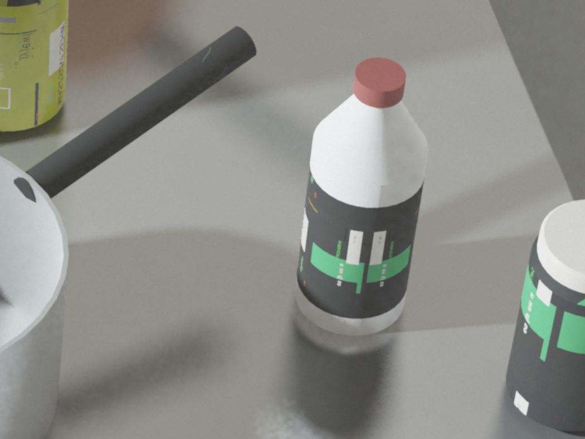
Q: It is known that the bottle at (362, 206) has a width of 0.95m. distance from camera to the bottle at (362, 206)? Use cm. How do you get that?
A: 0.95m can't be right, so I'll go by the picture.
Actual size ≈ 6.8 cm
Endpoints: (307, 188), (419, 204)
Size in pixels = √((419 - 307)² + (204 - 188)²) = 113 px
Focal length ≈ 2810 px
Distance = focal length · actual size / size in pixels = 2810 · 6.8 / 113 = 169.1 cm
